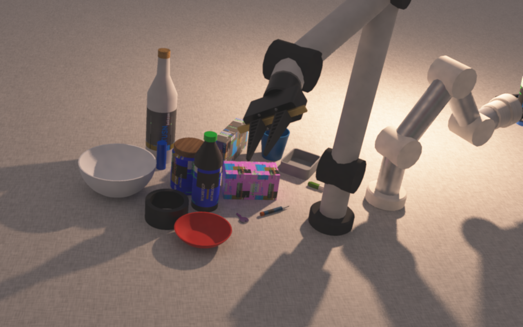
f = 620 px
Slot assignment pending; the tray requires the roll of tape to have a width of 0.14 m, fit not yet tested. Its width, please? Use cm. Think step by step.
Depth ≈ 137.2 cm
Edge pixels: (145, 208), (188, 210)
Size in the image = √((188 - 145)² + (210 - 208)²) = 43 px
Real size = depth · size in the image / focal length = 137.2 · 43 / 620 = 9.5 cm
